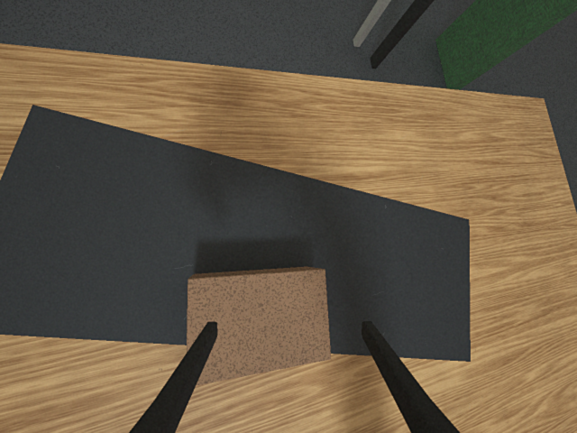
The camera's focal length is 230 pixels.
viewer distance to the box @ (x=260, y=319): 22 centimeters
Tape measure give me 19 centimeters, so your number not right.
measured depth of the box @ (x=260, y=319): 19 centimeters
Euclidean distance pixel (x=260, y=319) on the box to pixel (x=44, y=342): 17 centimeters
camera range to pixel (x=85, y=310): 20 centimeters
